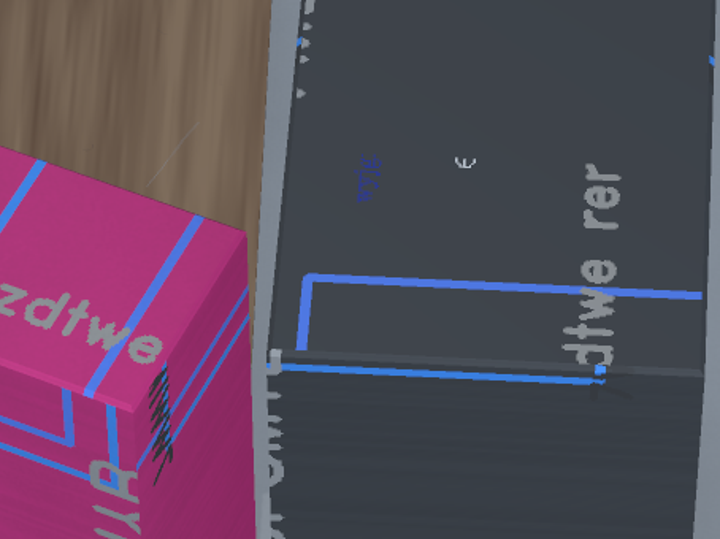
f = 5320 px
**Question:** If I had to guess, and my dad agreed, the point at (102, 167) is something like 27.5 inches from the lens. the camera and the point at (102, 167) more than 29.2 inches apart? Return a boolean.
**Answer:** true

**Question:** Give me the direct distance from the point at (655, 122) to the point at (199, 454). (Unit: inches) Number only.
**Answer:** 3.7

